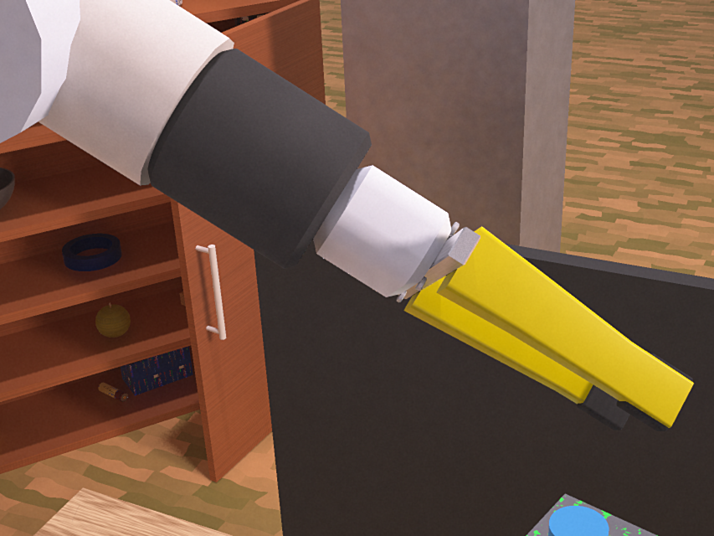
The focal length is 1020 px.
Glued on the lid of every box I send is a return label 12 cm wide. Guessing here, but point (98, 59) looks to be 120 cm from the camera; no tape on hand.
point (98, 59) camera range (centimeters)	31.4
